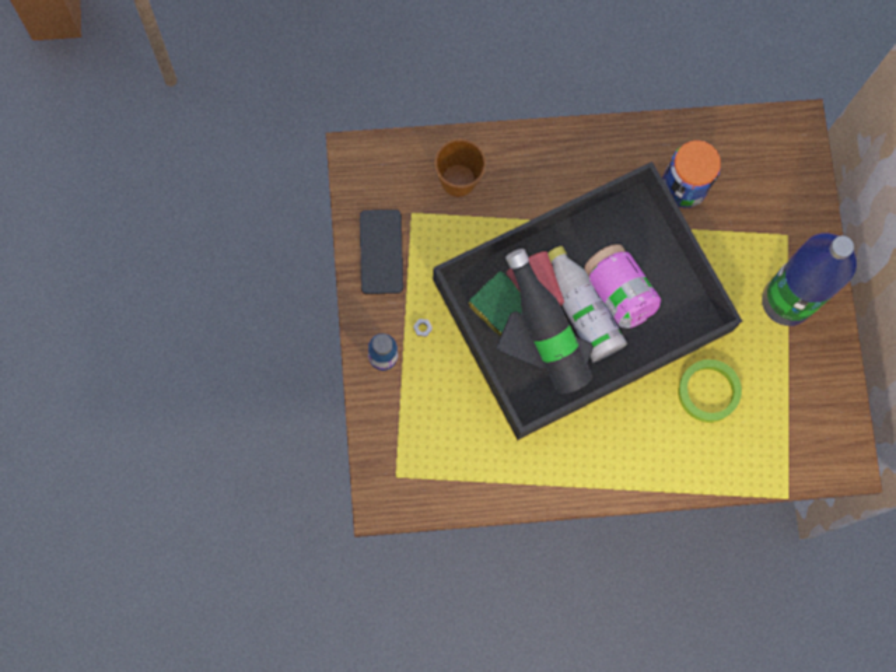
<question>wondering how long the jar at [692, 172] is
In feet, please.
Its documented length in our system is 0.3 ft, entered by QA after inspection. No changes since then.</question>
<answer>0.3 ft</answer>
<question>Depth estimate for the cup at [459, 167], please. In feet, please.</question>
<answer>roughly 6.9 ft</answer>
